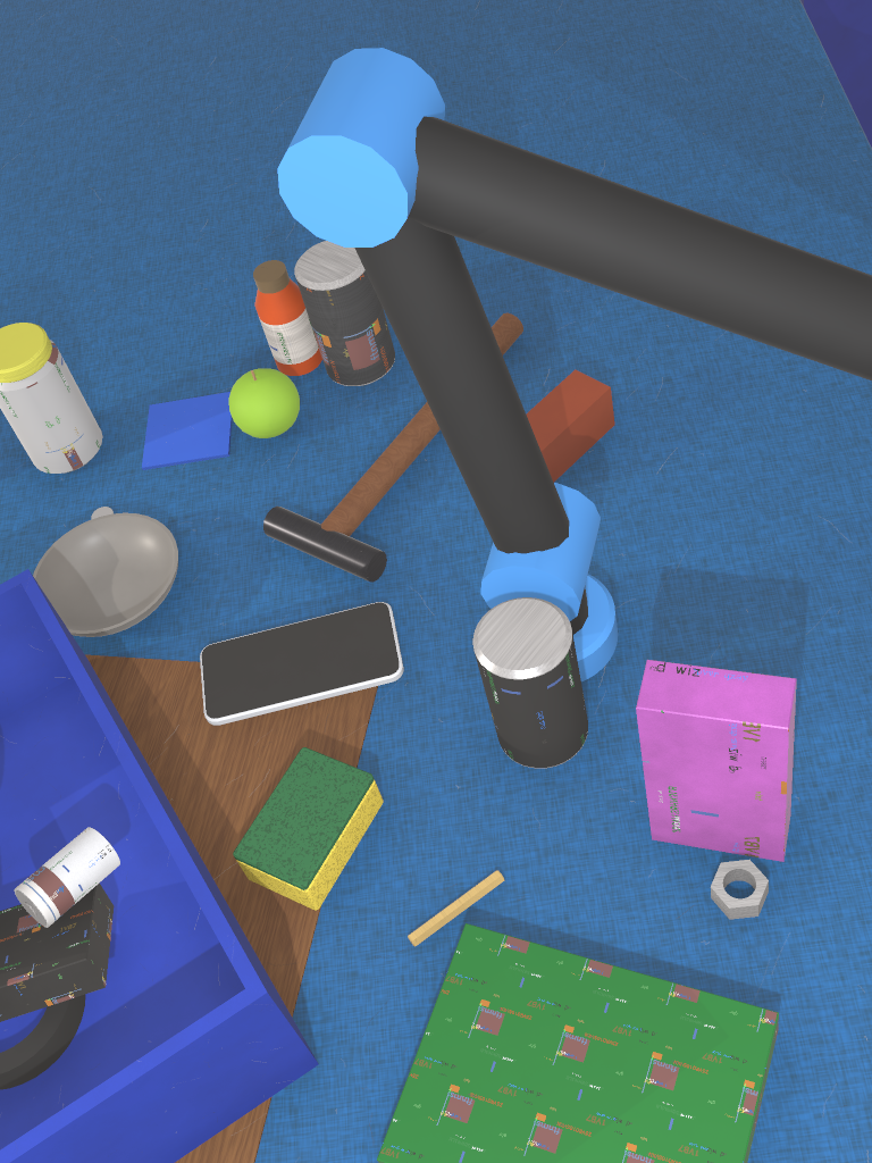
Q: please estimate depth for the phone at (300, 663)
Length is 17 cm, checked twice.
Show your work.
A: Real span = 17.0 cm (from the question)
Opposite edges: (202, 687), (397, 638)
Span in pixels = √((397 − 202)² + (687 − 638)²) = 201 px
Focal length ≈ 1370 px
Depth = focal length × real span ÷ span in pixels = 1370 × 17.0 ÷ 201 = 115.9 cm
